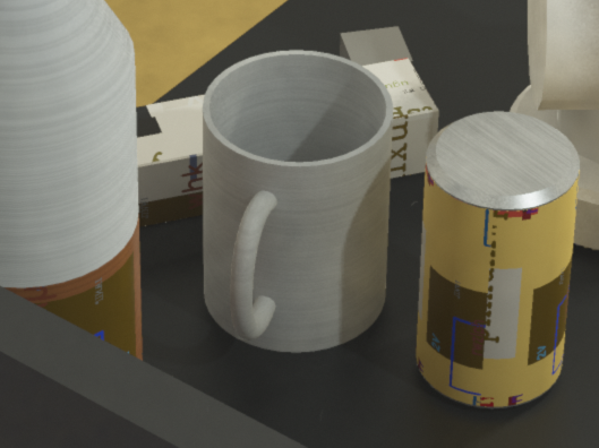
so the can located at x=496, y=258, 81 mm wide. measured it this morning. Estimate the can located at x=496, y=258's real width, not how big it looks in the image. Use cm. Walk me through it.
Actual size ≈ 8.1 cm (your figure)
No estimate is needed, so the answer is 8.1 cm.
